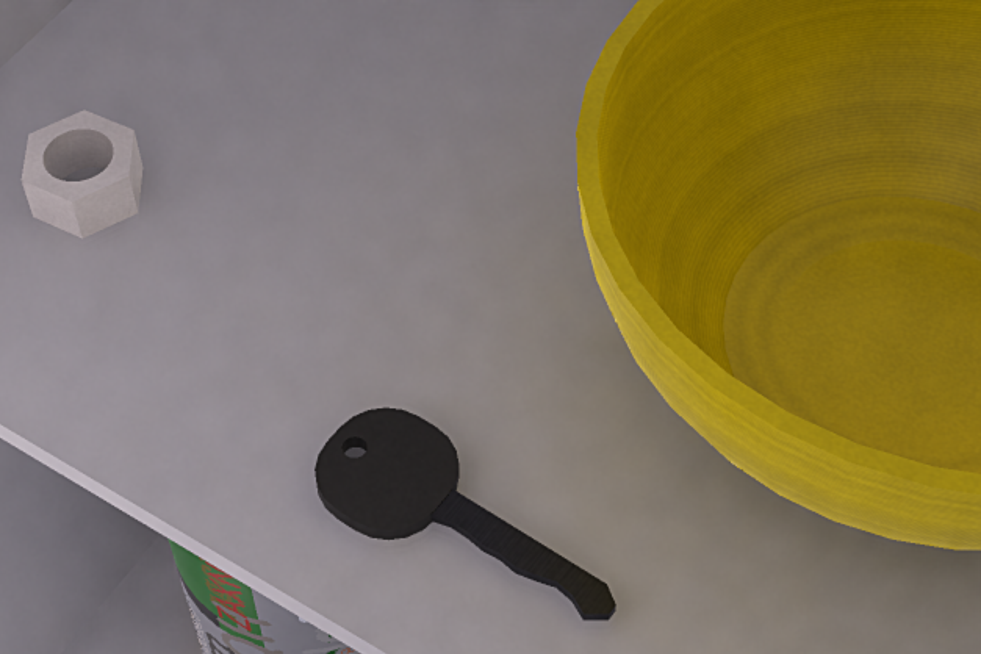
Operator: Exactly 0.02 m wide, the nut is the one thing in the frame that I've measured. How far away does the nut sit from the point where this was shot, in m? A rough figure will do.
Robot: 0.28
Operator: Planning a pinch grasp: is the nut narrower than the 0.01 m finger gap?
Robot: no
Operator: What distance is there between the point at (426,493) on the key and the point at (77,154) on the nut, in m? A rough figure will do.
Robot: 0.09
